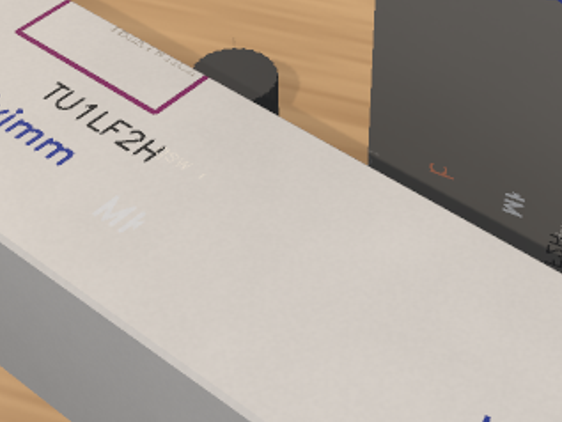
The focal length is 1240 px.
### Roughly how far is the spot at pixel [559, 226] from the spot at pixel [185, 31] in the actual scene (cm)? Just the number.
10.5

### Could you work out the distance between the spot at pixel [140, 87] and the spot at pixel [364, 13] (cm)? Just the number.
9.3

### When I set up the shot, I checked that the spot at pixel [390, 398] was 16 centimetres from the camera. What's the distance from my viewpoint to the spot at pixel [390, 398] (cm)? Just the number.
16

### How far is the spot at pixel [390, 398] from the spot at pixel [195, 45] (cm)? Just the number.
13.6

